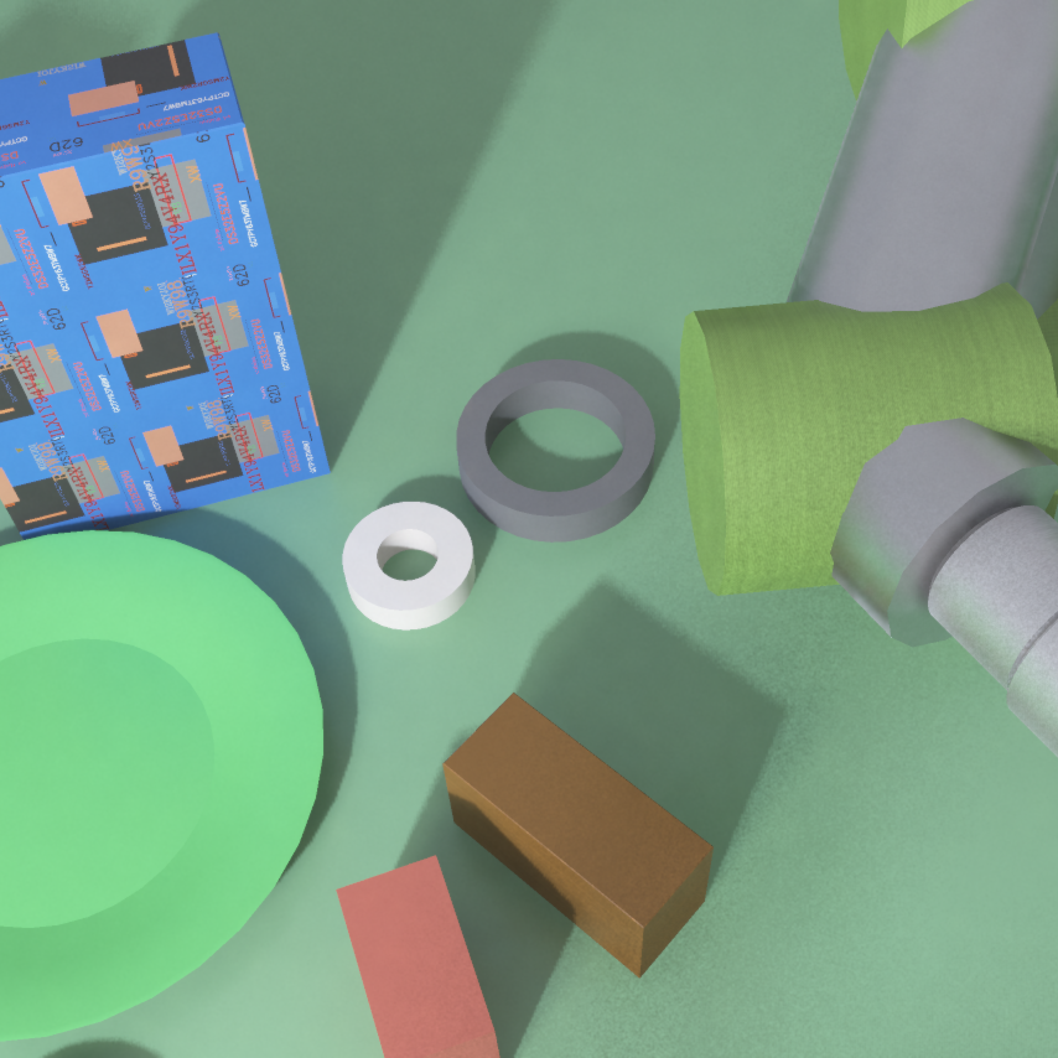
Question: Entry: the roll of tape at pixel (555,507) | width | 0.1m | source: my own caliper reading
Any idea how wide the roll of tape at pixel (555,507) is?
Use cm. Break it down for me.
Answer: True span = 10.0 cm (from the question)
Answer: 10.0 cm
